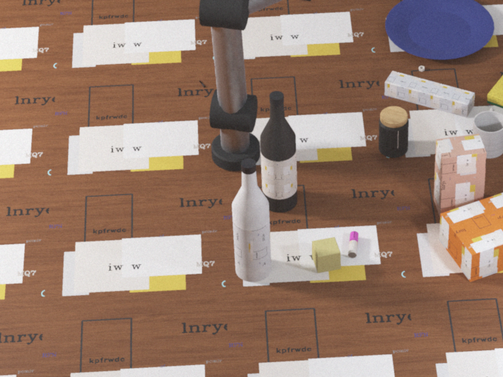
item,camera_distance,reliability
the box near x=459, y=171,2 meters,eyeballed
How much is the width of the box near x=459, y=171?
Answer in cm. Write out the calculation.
Depth ~ 421.7 cm
Edges: (435, 174), (485, 176)
Apparent size = sqrt((485 - 435)**2 + (176 - 174)**2) = 50 px
Focal length ~ 1970 px
True size = depth * apparent size / focal length = 421.7 * 50 / 1970 = 10.7 cm
